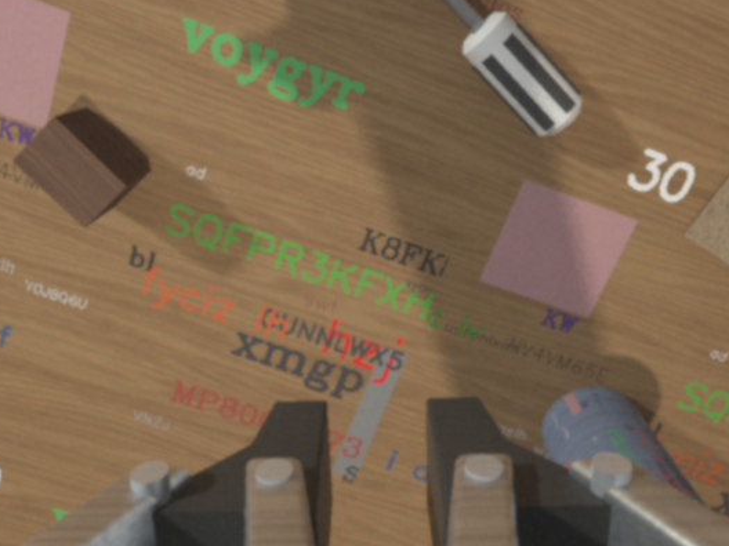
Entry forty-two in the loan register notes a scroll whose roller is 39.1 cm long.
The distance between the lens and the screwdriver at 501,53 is 29.1 cm.
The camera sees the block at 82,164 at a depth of 29.4 cm.
